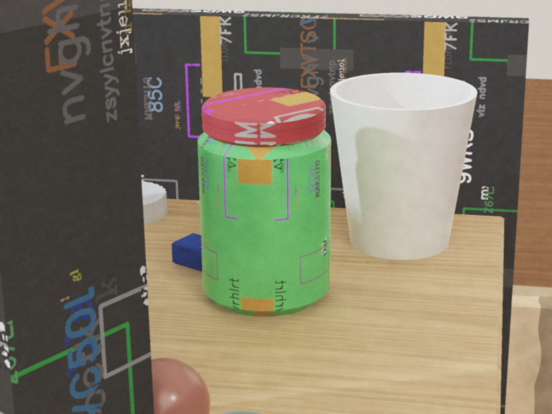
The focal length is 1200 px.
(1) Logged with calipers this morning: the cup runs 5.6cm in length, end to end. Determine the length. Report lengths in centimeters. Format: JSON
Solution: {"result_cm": 5.6}
